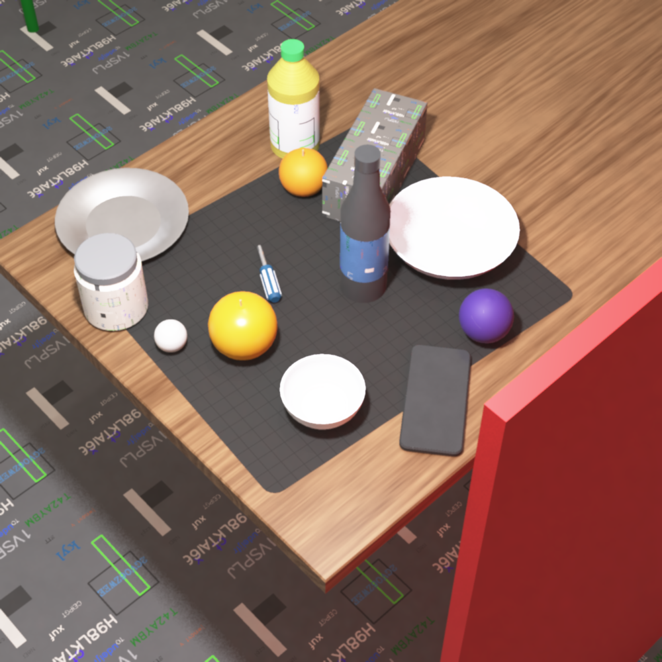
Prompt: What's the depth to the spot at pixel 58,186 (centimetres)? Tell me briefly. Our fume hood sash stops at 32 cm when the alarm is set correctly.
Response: About 265.7cm from the camera.

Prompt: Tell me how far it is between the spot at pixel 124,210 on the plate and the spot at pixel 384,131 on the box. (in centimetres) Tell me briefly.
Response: About 36.4cm.

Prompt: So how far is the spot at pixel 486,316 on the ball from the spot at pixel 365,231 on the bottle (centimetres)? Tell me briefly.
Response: Roughly 17.7cm in a straight line.

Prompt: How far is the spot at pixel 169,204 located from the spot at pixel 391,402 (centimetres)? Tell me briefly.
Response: ~42.7cm

